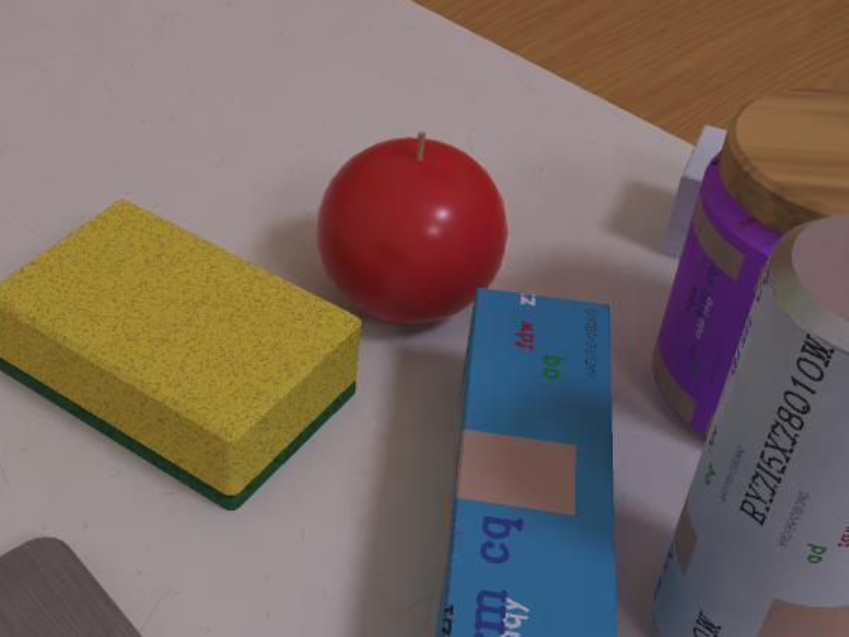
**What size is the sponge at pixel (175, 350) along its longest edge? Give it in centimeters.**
11.1 cm

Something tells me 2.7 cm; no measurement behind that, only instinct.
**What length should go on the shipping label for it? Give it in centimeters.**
11.1 cm

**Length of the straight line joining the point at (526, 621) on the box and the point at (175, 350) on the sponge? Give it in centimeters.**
14 cm

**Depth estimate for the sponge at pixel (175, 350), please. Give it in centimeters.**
40.9 cm

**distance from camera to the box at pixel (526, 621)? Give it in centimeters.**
32.8 cm

